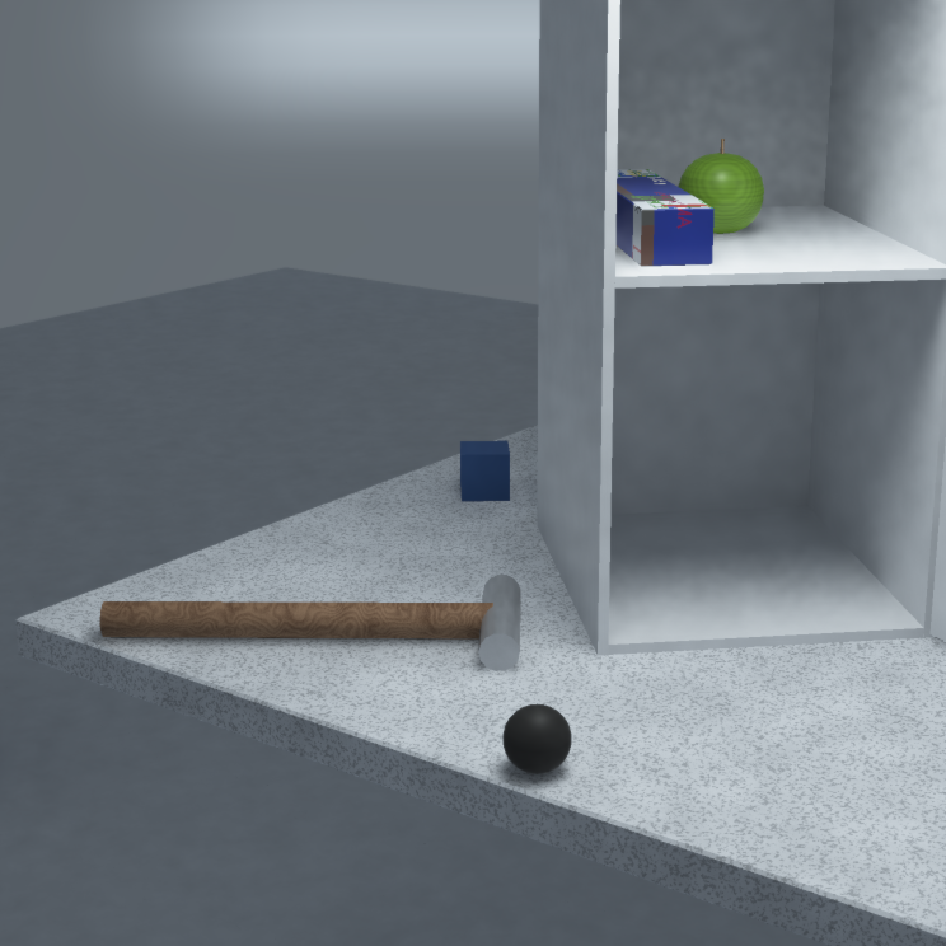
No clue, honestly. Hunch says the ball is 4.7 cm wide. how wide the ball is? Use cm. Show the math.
Depth ≈ 99.6 cm
Endpoints: (513, 715), (561, 763)
Size in pixels = √((561 − 513)² + (763 − 715)²) = 68 px
Focal length ≈ 1760 px
Actual size = depth × size in pixels ÷ focal length = 99.6 × 68 ÷ 1760 = 3.8 cm
